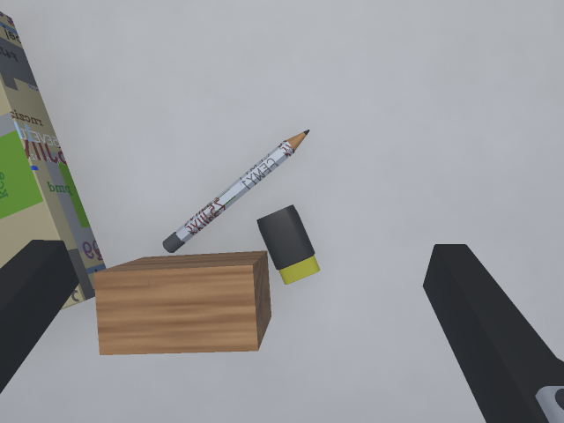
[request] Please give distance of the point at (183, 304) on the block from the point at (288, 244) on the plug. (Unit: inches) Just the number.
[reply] 2.6
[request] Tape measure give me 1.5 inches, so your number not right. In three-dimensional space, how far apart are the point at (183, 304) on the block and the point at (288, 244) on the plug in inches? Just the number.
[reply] 1.5
